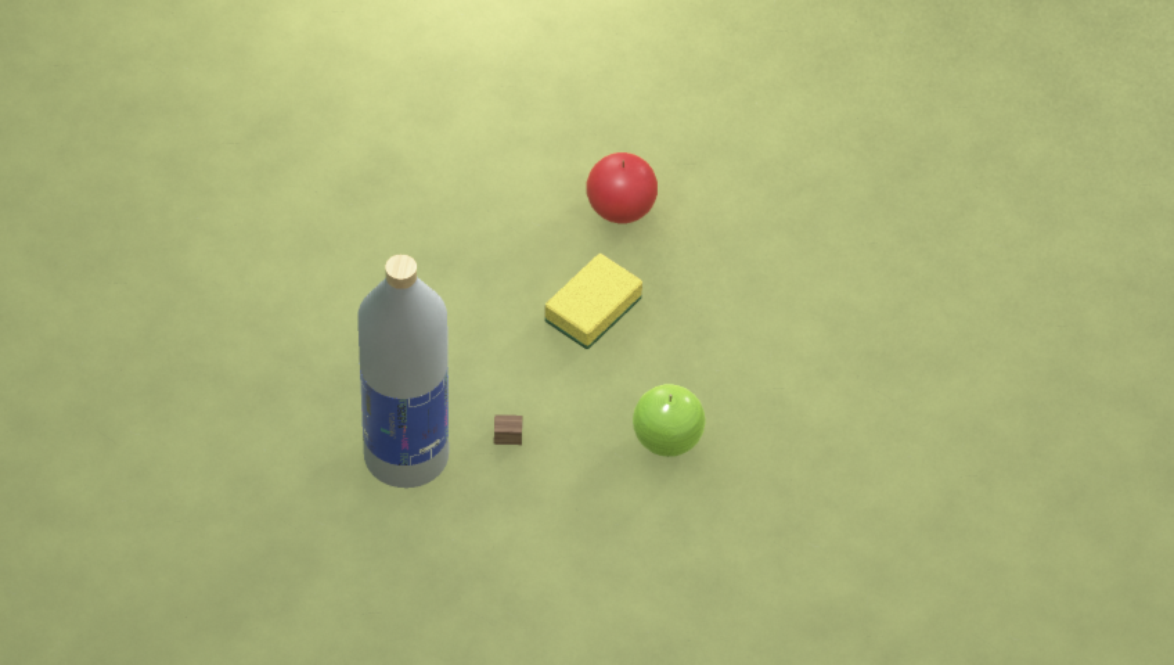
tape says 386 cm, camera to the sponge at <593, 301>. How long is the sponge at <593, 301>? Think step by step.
Distance = 386.0 cm (your figure)
Endpoints: (562, 332), (623, 270)
Size in pixels = √((623 − 562)² + (332 − 270)²) = 87 px
Focal length ≈ 3650 px
Real size = distance × size in pixels ÷ focal length = 386.0 × 87 ÷ 3650 = 9.2 cm
